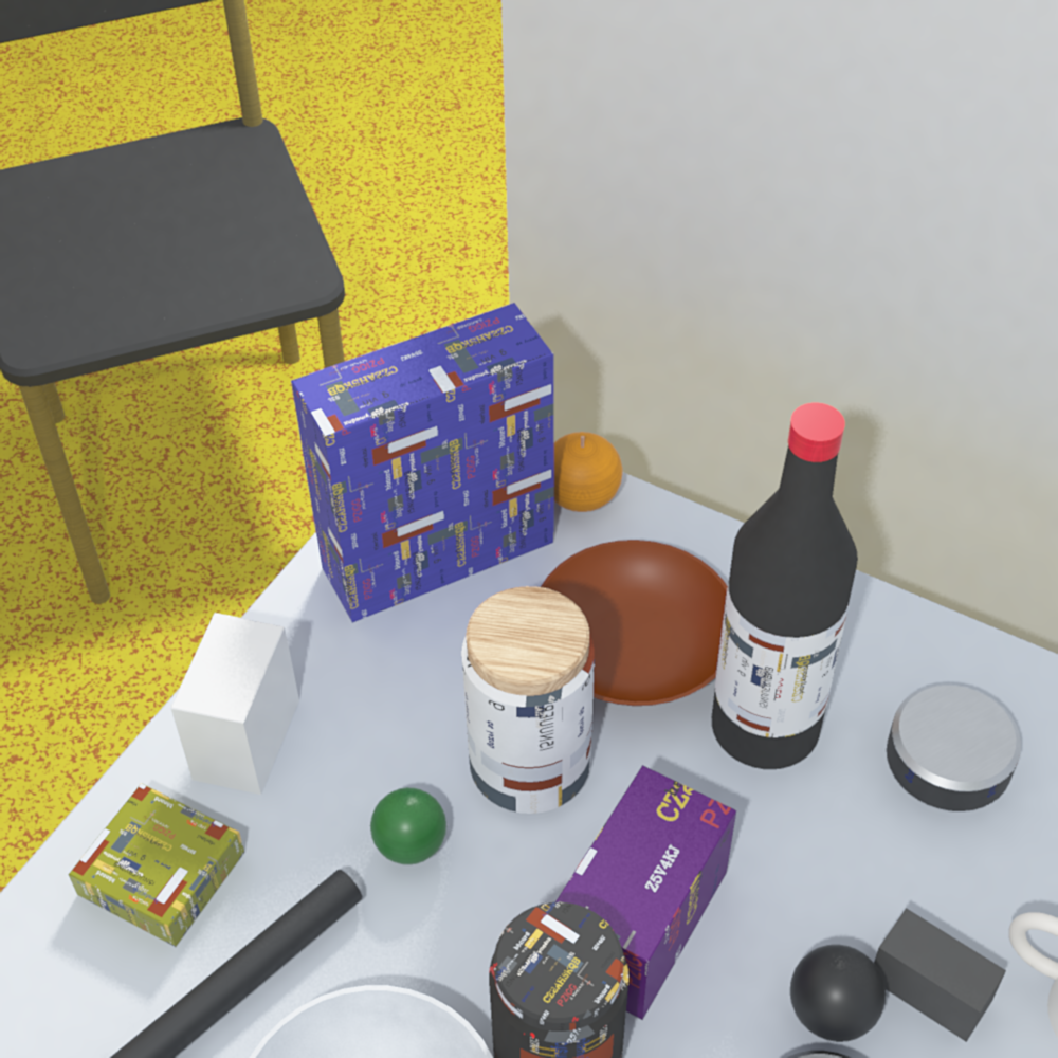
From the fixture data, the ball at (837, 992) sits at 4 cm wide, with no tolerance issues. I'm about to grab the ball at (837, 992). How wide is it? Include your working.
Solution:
Physical span ≈ 4.0 cm, as given
There's nothing to calculate: the width is 4.0 cm.
